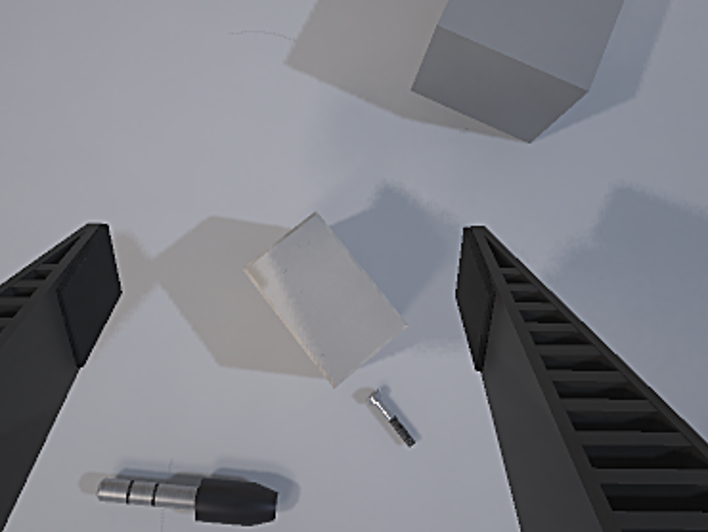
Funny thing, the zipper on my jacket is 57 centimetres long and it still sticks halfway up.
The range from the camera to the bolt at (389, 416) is 19 centimetres.
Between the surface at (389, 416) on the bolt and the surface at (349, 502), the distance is 3 centimetres.
